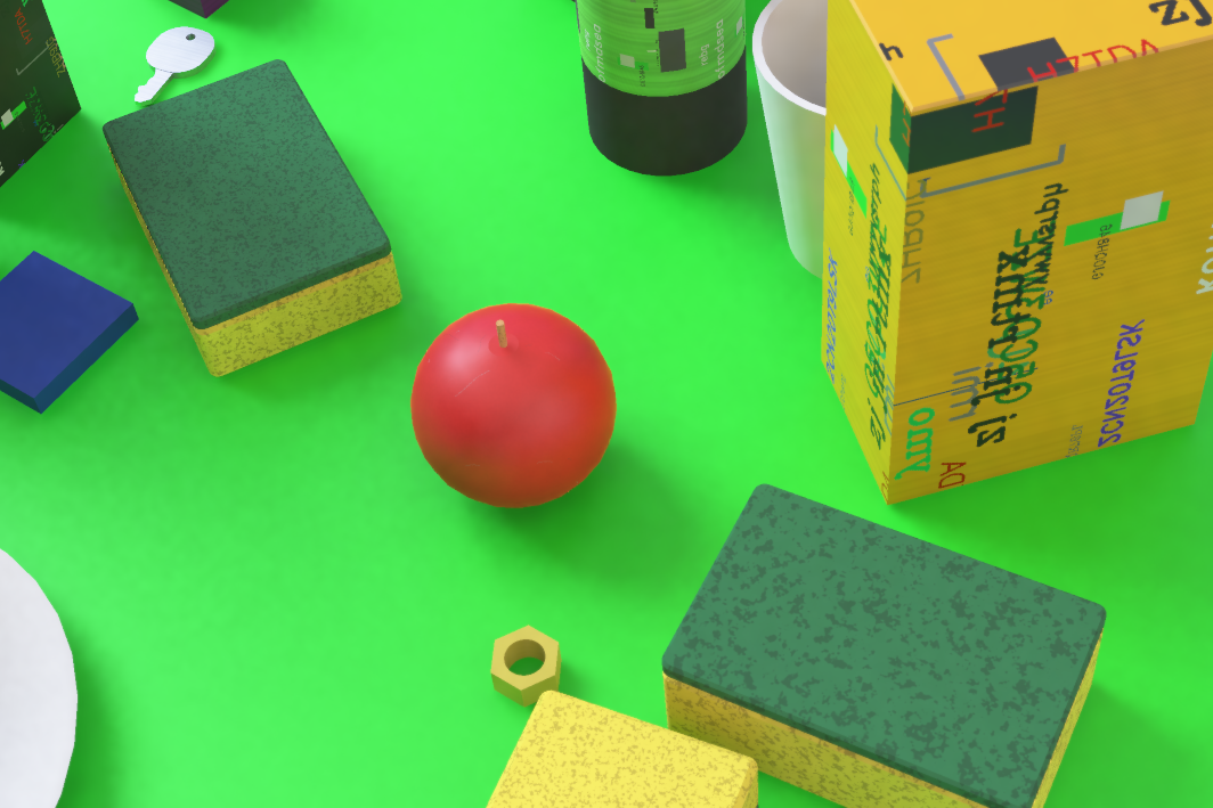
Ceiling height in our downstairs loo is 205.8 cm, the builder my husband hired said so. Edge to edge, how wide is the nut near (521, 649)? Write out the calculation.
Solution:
Depth ≈ 59.1 cm
Endpoints: (491, 662), (560, 669)
Apparent span = √((560 − 491)² + (669 − 662)²) = 69 px
Focal length ≈ 2000 px
Physical span = depth × apparent span ÷ focal length = 59.1 × 69 ÷ 2000 = 2.0 cm
